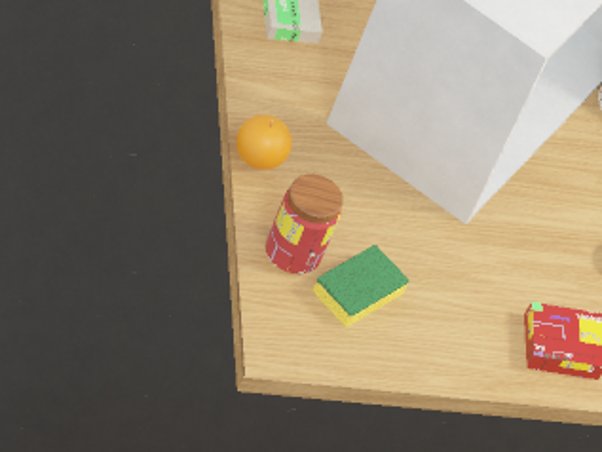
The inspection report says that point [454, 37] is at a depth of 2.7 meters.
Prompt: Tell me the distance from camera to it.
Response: 2.7 meters.

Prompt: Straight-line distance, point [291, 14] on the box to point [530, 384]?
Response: Roughly 0.44 meters.

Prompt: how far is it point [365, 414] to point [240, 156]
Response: Roughly 0.89 meters.

